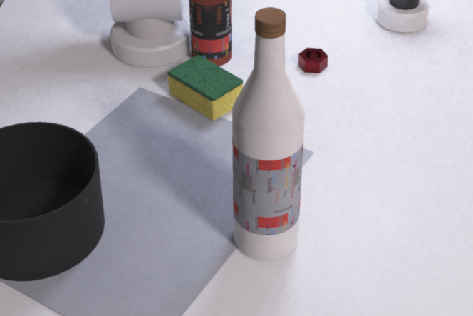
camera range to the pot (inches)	40.7
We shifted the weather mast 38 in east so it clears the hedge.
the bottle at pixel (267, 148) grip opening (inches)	2.9
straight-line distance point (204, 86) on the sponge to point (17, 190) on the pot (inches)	11.4
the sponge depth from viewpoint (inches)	45
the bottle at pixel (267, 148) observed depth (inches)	33
